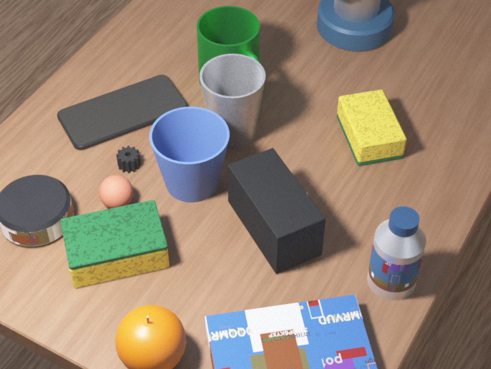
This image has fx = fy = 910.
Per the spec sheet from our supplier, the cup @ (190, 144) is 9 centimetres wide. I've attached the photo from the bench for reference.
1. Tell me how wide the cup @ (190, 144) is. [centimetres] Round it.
9
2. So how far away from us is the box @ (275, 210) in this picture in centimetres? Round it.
106
